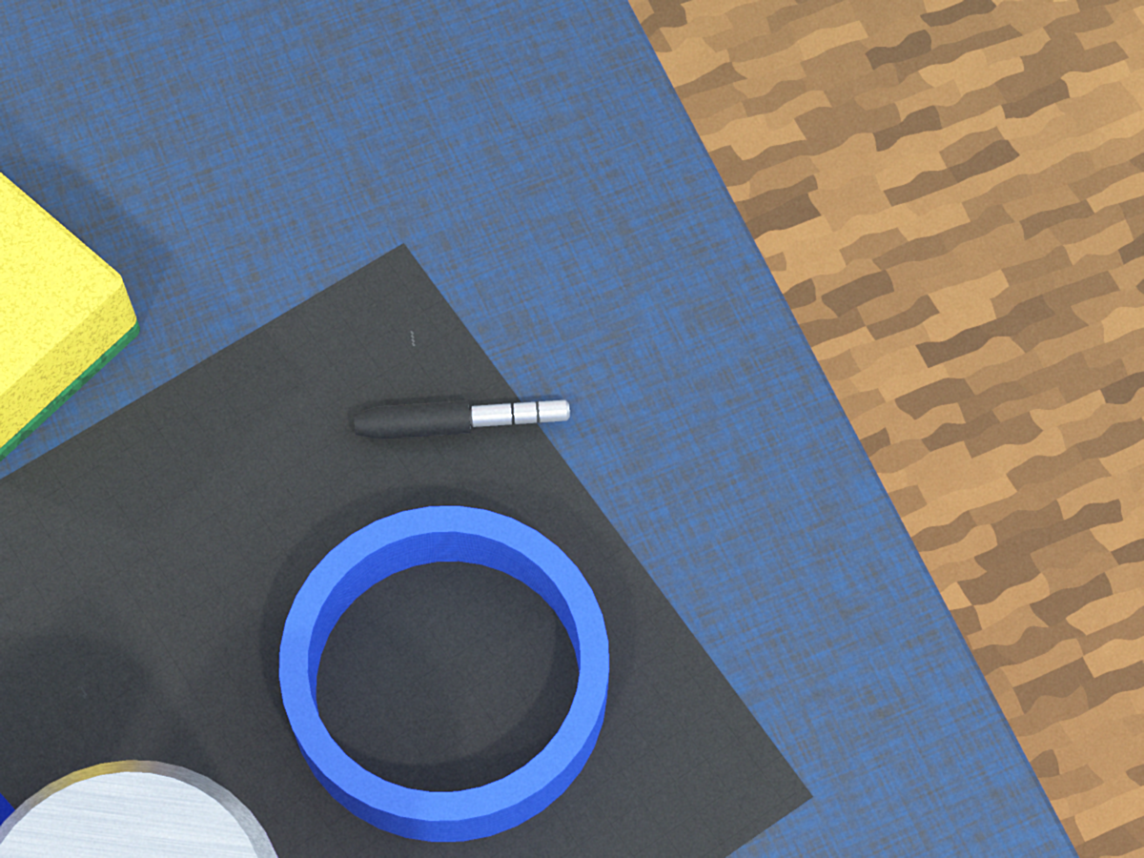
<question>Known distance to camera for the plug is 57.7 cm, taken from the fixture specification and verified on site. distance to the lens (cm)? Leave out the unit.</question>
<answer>57.7</answer>
